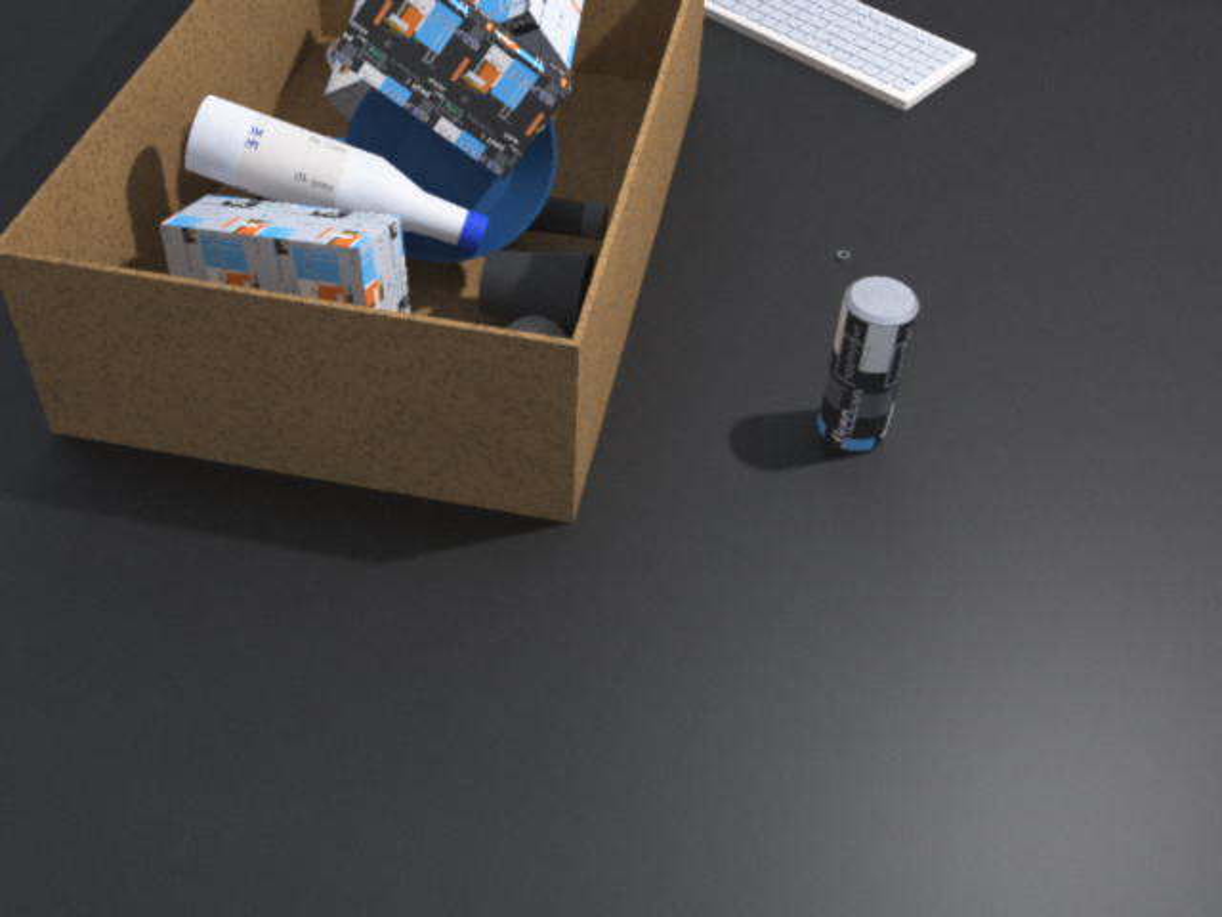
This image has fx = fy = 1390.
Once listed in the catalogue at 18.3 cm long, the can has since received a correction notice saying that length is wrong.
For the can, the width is 5.2 cm.
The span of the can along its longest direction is 13.7 cm.
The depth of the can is 99.3 cm.
